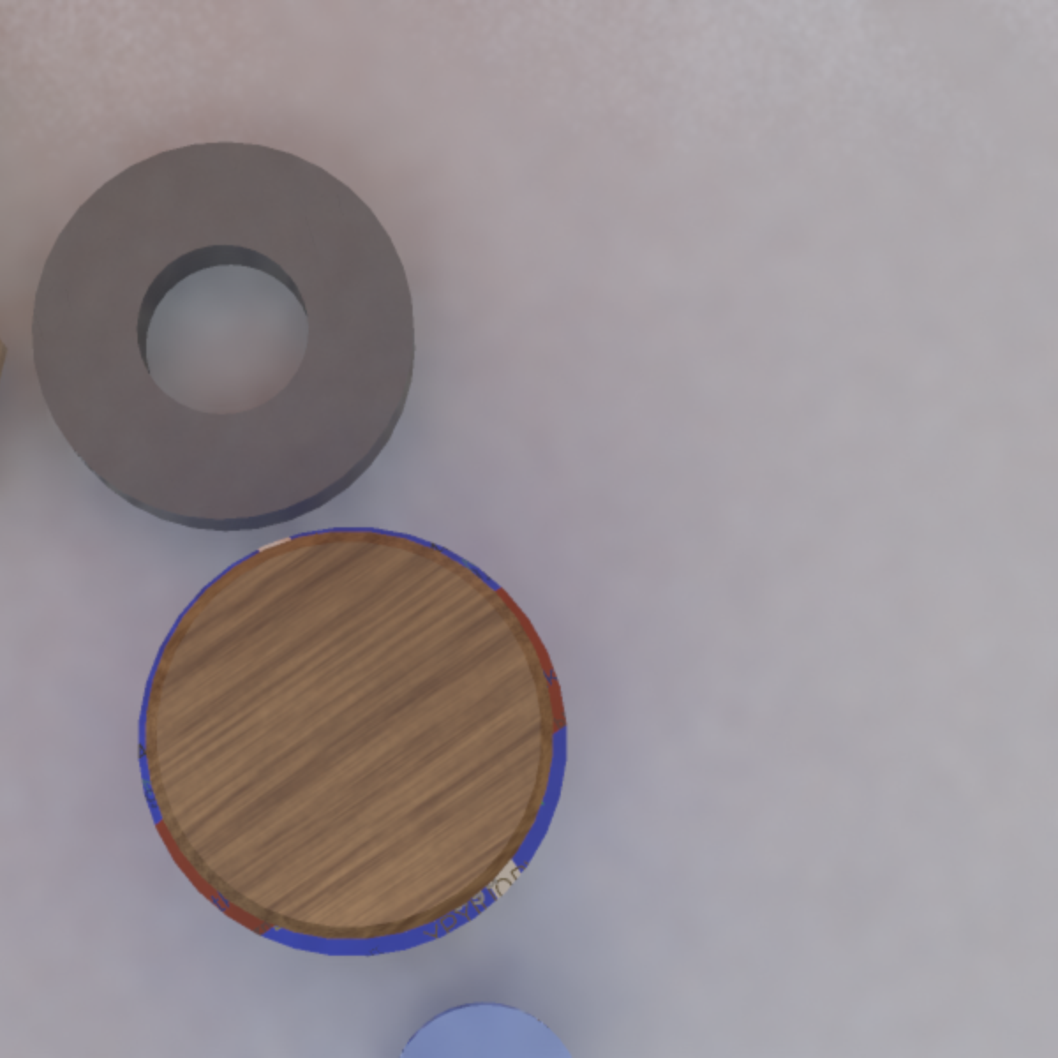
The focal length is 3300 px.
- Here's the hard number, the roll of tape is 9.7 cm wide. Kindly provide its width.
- The roll of tape has a width of 9.7 cm.
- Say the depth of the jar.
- Relative to the camera, the jar sits at a depth of 71.2 cm.
